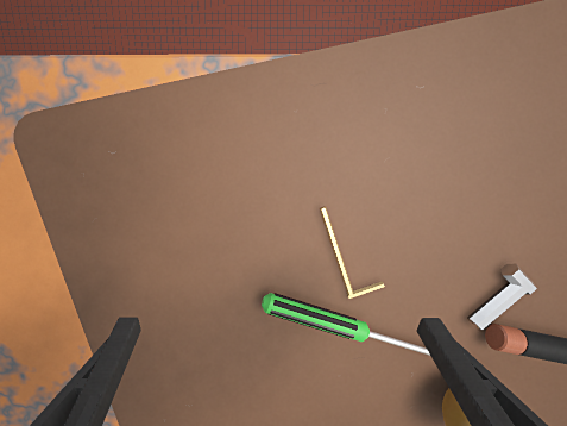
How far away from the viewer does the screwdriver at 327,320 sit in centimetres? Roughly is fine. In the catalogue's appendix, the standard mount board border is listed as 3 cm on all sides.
18

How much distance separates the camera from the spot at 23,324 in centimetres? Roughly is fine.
17

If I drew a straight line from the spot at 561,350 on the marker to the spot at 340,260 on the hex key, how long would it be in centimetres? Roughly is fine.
14

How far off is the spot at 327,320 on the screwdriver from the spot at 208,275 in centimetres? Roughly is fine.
7

